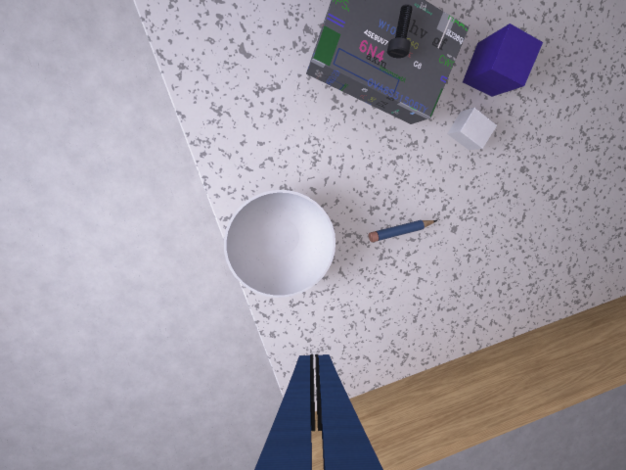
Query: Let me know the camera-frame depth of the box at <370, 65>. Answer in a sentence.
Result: That's 30.2 cm.
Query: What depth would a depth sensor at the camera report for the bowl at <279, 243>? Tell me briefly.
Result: 37.6 cm, roughly.
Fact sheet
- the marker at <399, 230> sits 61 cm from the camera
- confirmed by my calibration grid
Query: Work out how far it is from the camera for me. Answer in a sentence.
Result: The answer is 61 cm.
